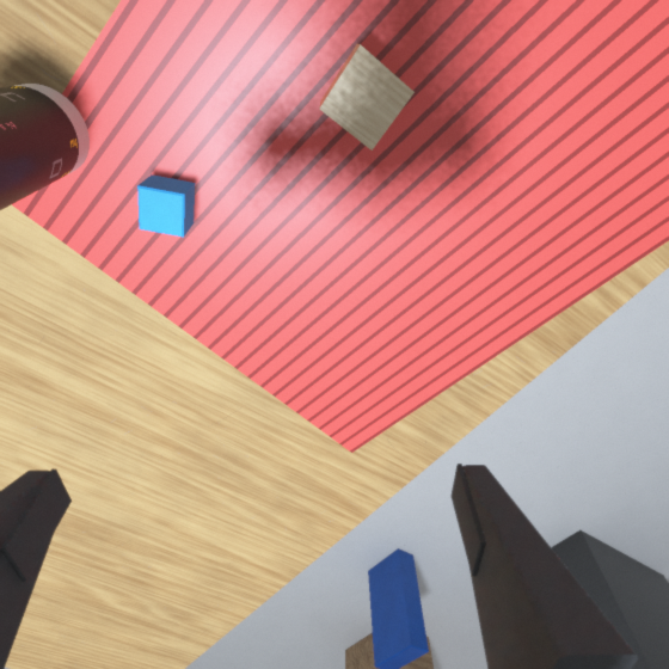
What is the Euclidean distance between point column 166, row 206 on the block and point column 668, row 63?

It comes to 0.308 m.

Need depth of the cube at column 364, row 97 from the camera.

That's 0.244 m.

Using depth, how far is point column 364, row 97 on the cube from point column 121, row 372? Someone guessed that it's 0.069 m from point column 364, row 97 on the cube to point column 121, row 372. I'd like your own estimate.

0.289 m or so.

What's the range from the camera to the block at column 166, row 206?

Depth: 0.283 m.

